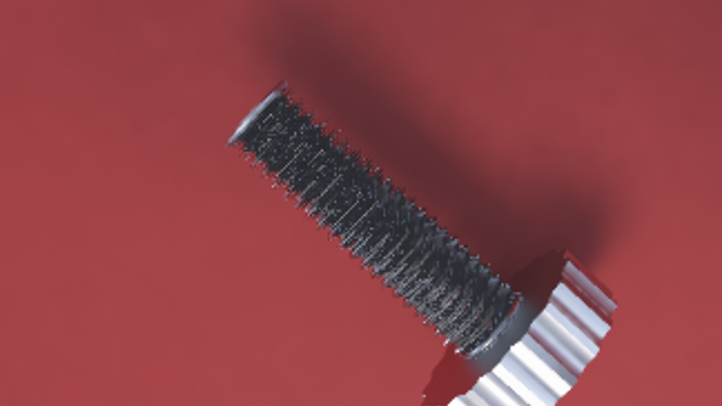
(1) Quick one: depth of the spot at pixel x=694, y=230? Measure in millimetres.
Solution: 211
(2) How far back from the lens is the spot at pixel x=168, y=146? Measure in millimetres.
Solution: 224
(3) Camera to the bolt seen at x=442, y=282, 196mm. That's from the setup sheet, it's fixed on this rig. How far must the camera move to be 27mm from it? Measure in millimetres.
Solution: 169
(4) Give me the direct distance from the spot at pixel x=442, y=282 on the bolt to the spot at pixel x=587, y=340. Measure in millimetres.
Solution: 27
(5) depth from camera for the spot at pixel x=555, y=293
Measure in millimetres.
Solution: 189
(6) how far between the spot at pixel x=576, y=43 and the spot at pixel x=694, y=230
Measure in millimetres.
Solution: 42
